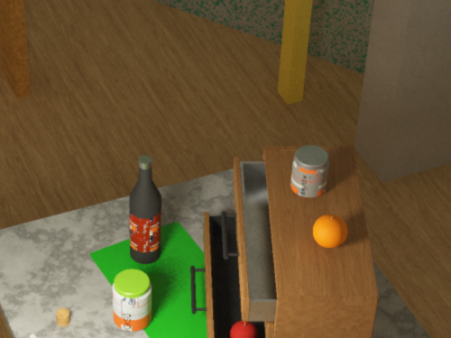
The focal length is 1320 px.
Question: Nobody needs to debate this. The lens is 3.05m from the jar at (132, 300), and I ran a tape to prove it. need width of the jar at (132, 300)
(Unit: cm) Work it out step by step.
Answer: Distance ~ 305.0 cm, as given
Endpoints: (113, 300), (151, 300)
Span in the image = 151 - 113 = 38 px
Actual span = distance * span in the image / focal length = 305.0 * 38 / 1320 = 8.8 cm
